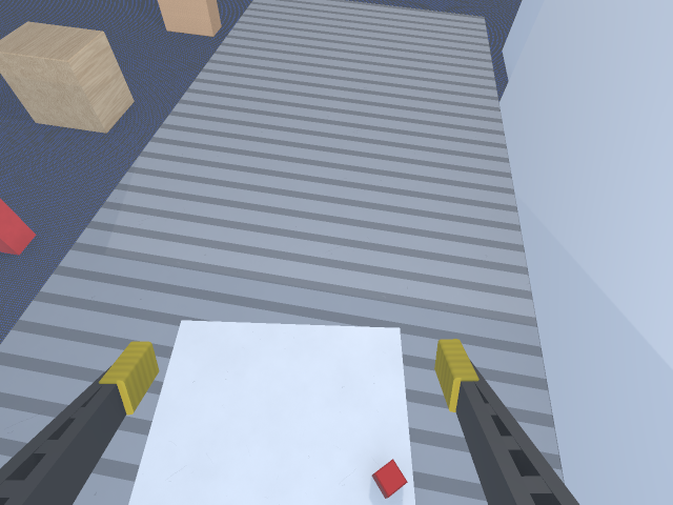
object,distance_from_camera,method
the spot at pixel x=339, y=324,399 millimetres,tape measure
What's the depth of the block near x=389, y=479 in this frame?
300 millimetres from the camera.
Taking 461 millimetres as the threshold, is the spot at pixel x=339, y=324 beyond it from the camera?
no
